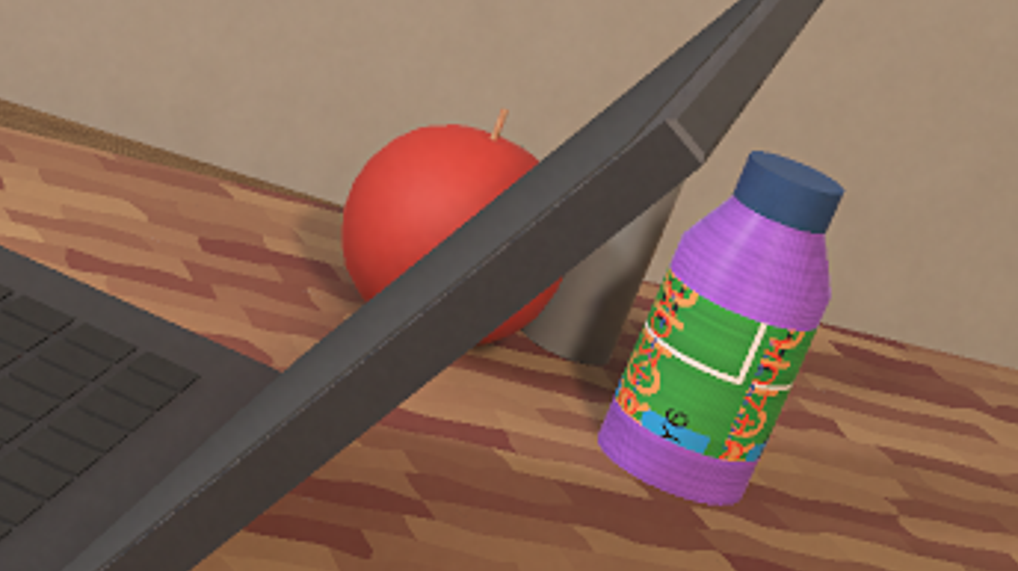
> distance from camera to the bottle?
764 mm.
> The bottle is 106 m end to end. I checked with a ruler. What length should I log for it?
I think there's been a mix-up: it looks like 106 mm, not 106 m.
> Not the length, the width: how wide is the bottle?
47 mm.
